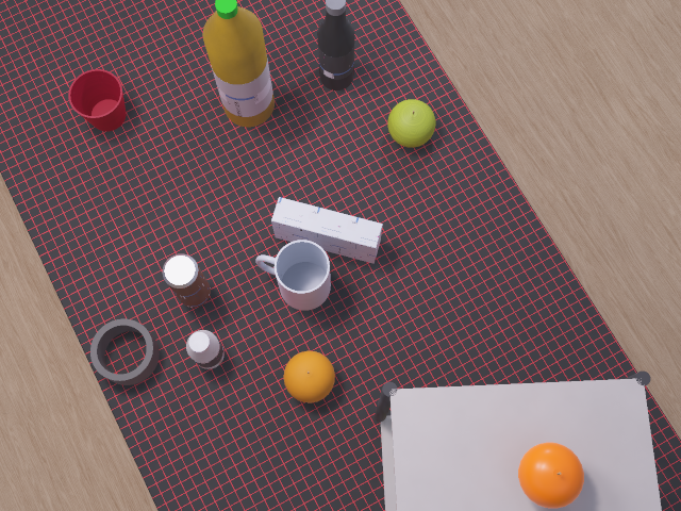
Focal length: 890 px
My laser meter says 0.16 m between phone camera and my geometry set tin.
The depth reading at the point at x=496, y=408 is 1.074 m.
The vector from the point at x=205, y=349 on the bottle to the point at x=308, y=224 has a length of 0.247 m.
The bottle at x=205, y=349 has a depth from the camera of 1.308 m.
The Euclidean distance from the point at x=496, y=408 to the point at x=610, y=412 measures 0.137 m.
